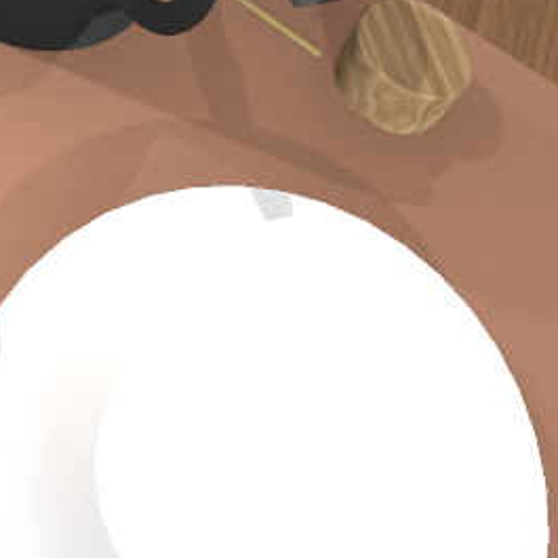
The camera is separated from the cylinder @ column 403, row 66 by 258 mm.
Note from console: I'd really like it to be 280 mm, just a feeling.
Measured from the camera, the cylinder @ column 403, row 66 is 258 mm away.
